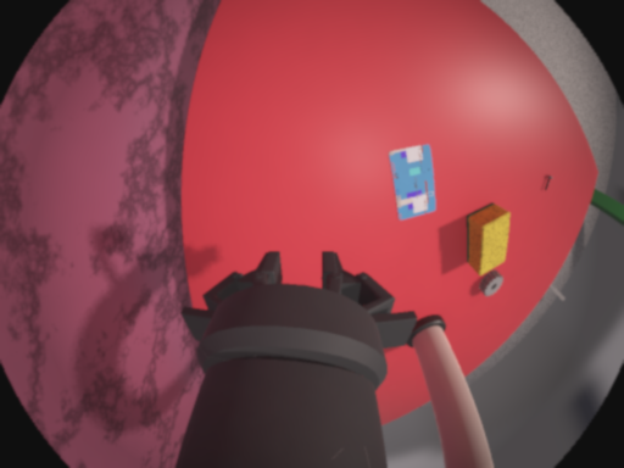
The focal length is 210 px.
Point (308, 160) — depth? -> 21.2 centimetres.
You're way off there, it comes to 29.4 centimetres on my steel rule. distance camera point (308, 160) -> 29.4 centimetres.
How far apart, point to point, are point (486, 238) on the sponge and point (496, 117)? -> 23.2 centimetres.
